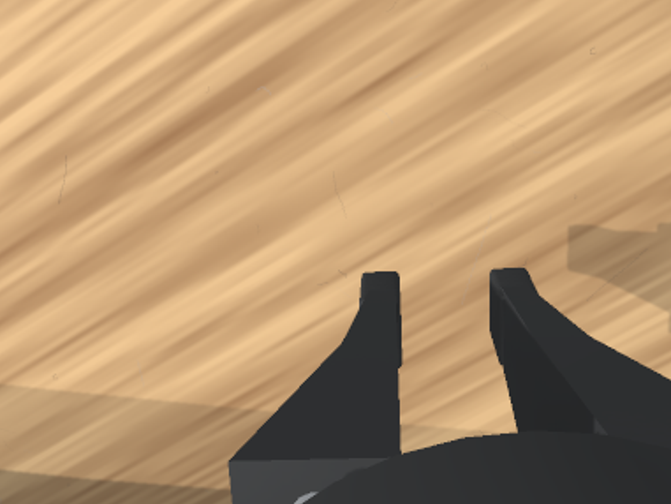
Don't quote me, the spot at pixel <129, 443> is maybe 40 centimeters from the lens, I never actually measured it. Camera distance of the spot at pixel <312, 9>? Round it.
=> 22 centimeters
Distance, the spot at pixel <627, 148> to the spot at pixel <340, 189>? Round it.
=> 8 centimeters
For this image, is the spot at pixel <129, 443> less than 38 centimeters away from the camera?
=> Yes
